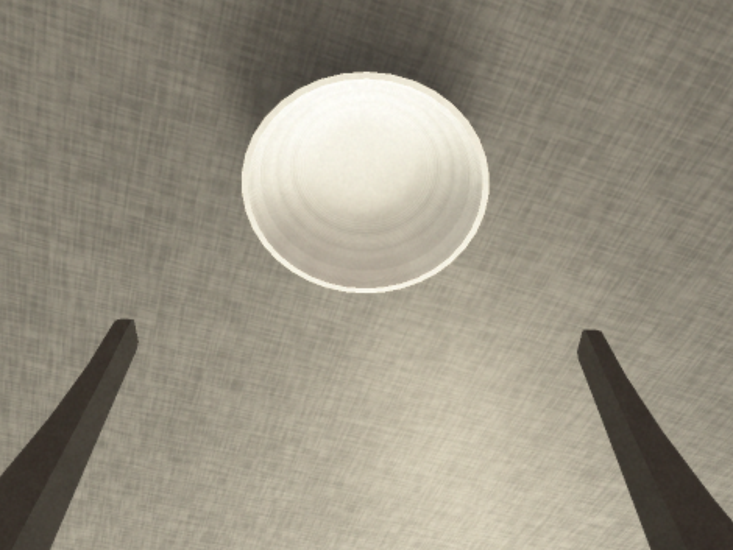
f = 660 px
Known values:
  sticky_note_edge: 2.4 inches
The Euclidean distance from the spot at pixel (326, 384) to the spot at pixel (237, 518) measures 6 inches.
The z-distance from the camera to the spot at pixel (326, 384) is 17 inches.
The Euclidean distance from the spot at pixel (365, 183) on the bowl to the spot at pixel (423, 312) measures 4 inches.
